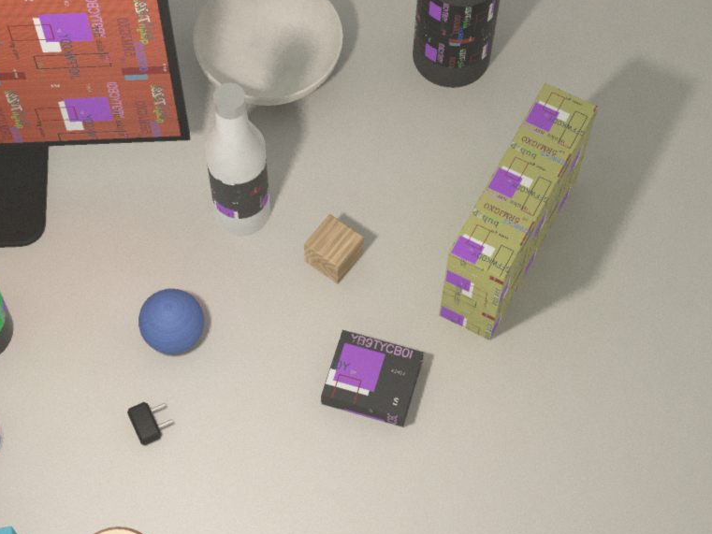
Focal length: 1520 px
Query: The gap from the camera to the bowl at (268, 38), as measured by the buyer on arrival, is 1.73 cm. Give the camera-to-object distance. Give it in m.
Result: It looks closer to 1.73 meters, so I'd double-check that 1.73 cm.
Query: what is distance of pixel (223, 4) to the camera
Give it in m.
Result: Approximately 1.71 meters.
